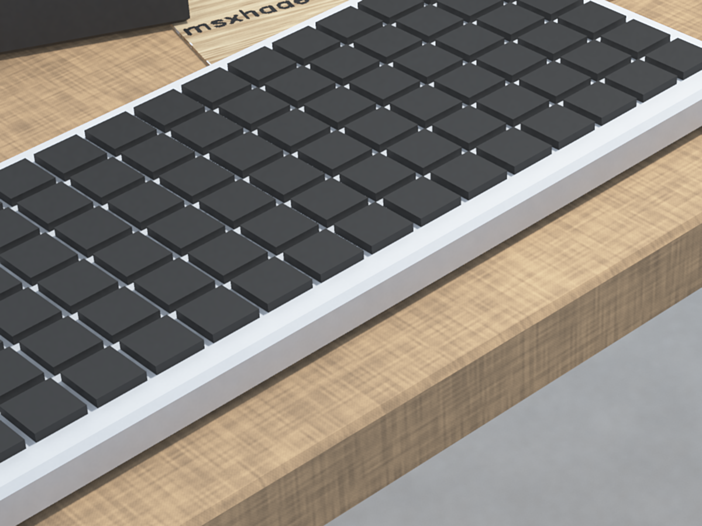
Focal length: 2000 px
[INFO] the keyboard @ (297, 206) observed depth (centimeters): 58
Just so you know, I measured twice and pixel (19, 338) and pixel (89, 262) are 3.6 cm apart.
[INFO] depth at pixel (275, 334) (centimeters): 53.7
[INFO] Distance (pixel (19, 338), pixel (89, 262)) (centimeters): 3.6
